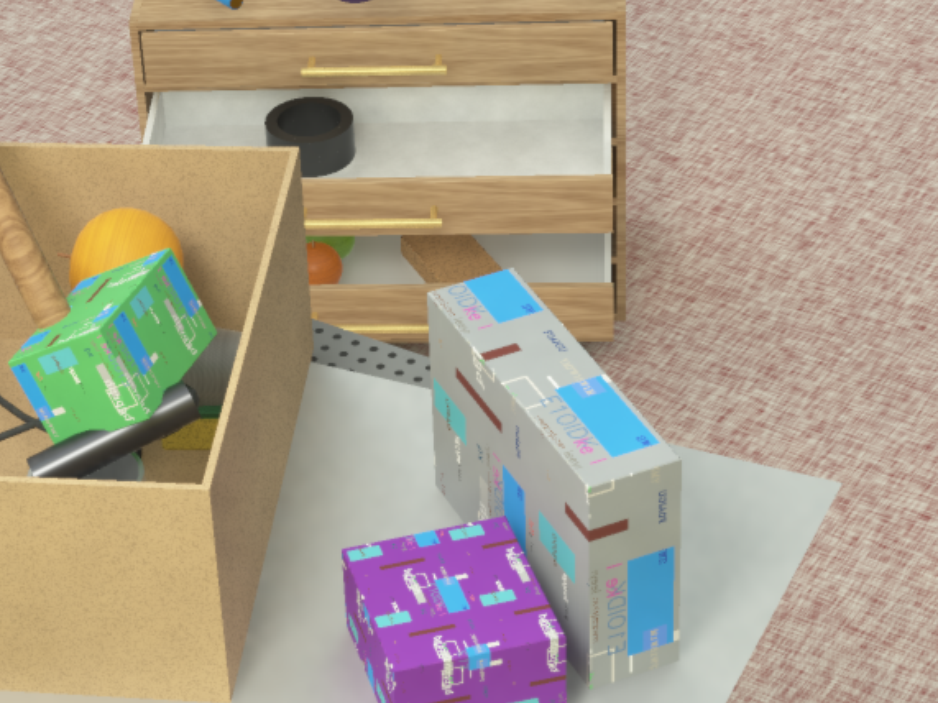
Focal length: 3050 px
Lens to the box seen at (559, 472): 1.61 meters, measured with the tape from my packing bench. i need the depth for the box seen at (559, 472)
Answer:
It's 1.61 meters, as stated.
